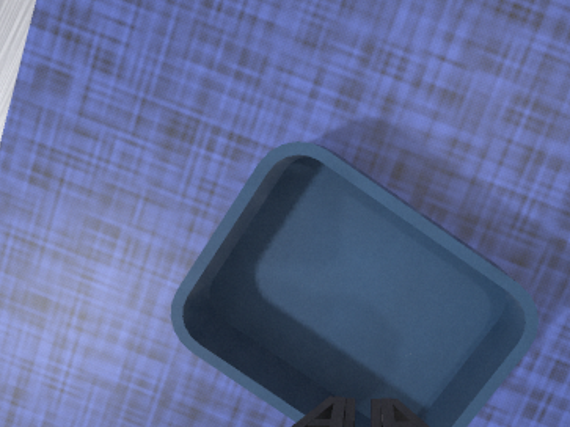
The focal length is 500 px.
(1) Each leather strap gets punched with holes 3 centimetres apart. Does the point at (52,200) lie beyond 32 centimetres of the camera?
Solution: No.
